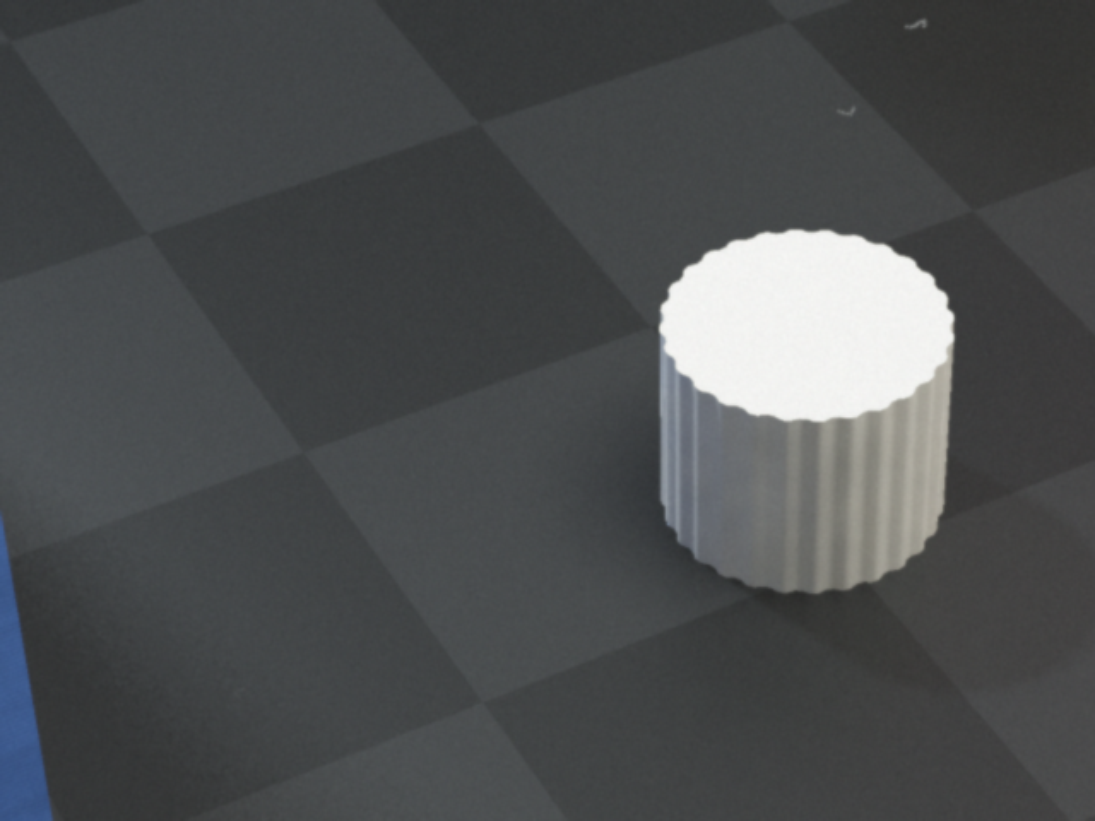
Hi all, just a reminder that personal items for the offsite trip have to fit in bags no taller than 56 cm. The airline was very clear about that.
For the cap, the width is 3 cm.
